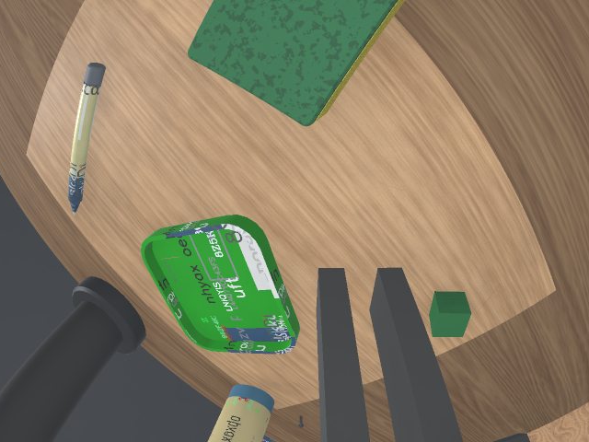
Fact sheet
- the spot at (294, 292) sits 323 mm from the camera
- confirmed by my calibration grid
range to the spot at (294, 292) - 323 mm.
